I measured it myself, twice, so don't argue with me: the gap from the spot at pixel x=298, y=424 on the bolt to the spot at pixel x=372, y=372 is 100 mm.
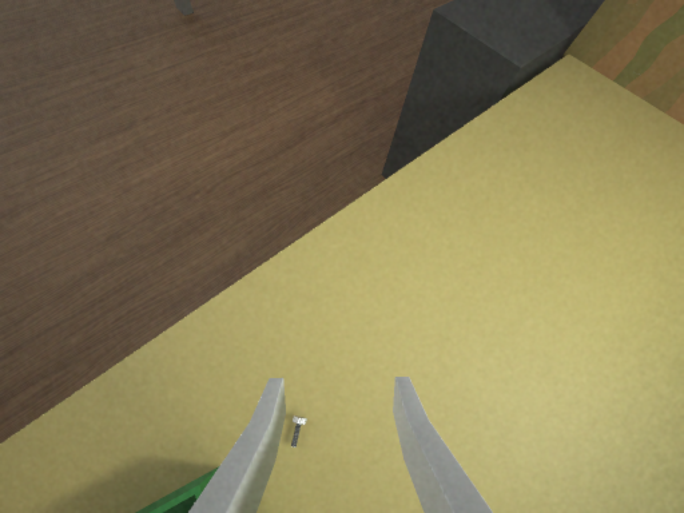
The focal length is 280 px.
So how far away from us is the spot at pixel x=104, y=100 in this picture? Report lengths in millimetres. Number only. 1186
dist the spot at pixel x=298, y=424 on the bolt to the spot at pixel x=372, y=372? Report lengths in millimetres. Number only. 100
